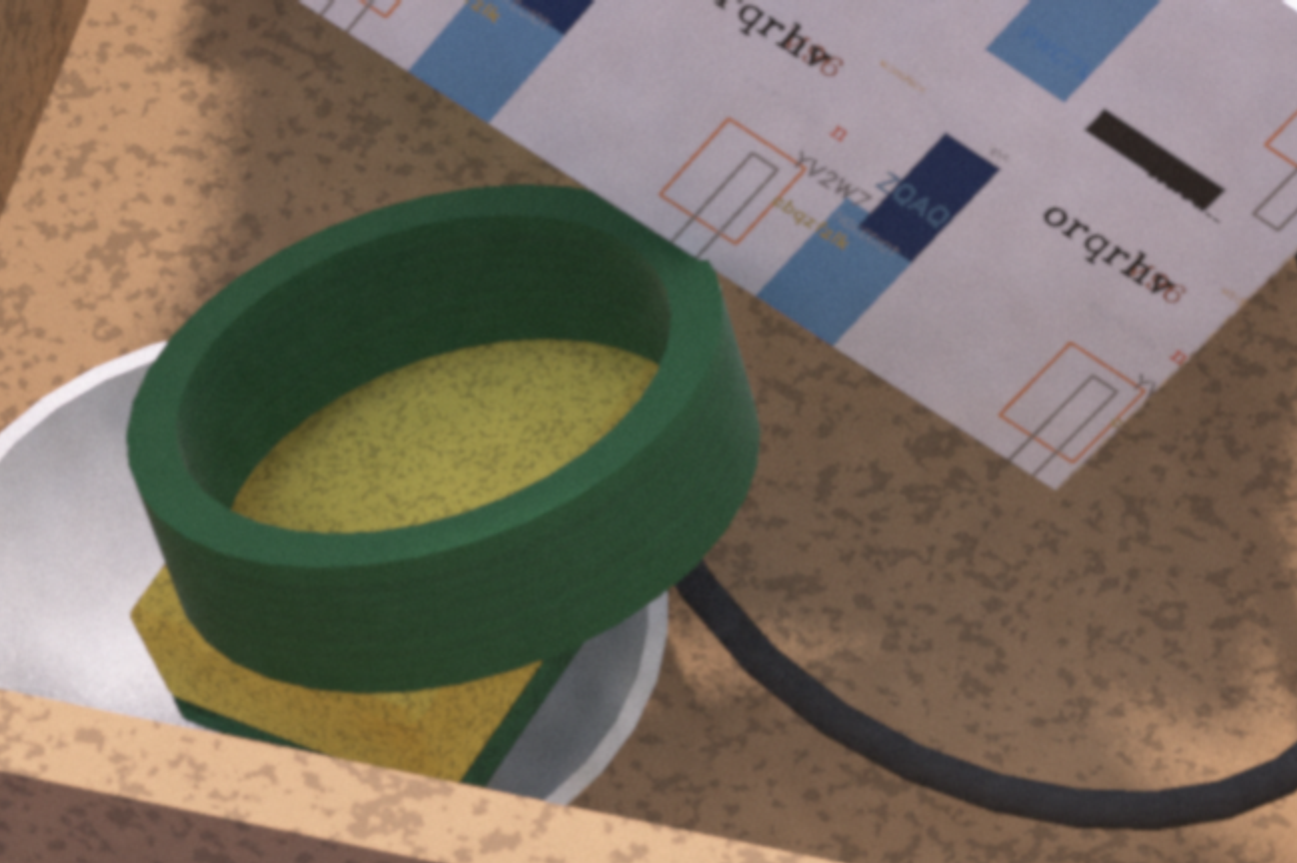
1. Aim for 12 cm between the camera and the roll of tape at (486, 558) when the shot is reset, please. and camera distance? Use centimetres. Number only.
92.2
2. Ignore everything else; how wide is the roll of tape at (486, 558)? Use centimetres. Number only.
9
